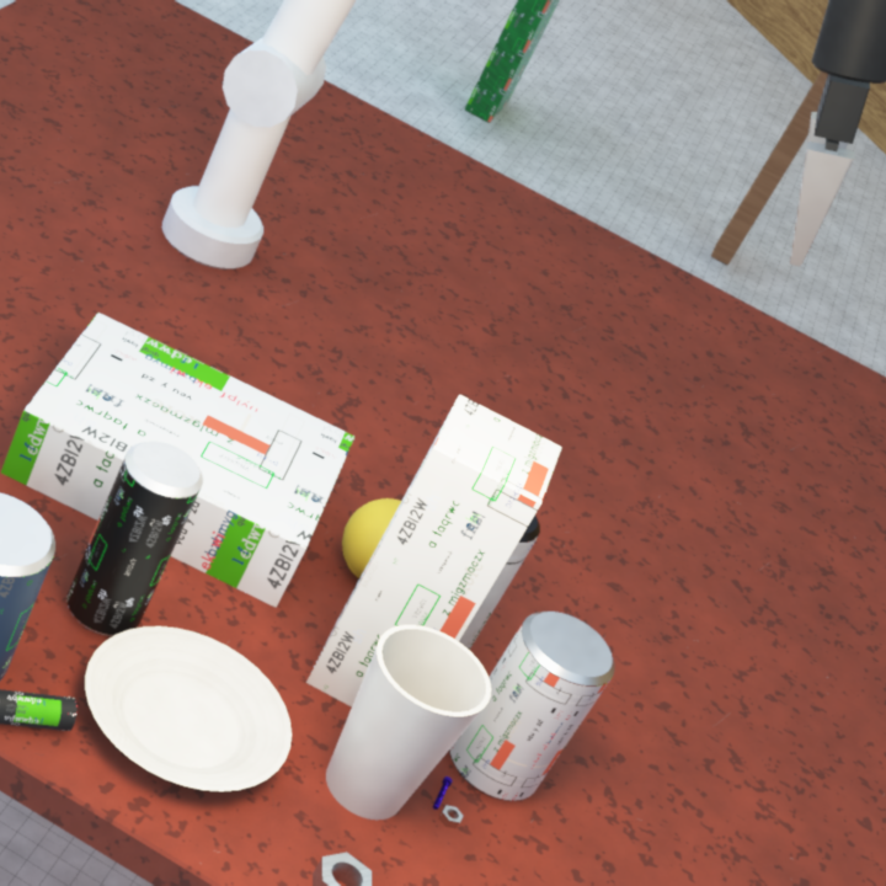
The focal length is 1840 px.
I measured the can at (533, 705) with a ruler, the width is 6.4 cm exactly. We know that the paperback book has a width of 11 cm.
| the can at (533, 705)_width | 6.4 cm |
